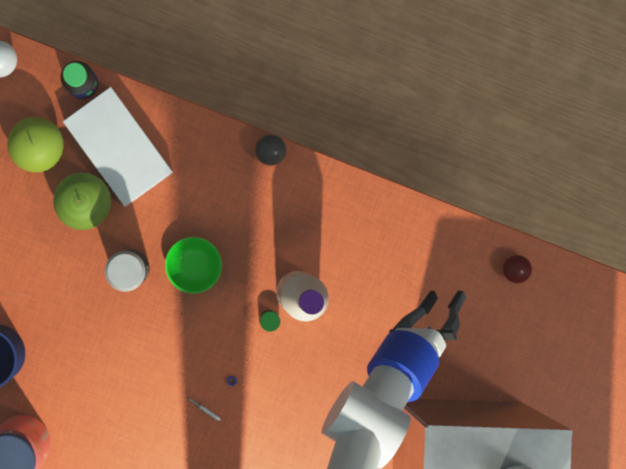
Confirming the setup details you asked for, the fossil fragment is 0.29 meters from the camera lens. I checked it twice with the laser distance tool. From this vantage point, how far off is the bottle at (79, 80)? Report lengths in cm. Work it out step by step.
True span ≈ 4.3 cm
Edges: (68, 91), (90, 68)
Span in the image = √((90 - 68)² + (91 - 68)²) = 32 px
Focal length ≈ 1260 px
Distance = focal length × true span / span in the image = 1260 × 4.3 / 32 = 169.3 cm
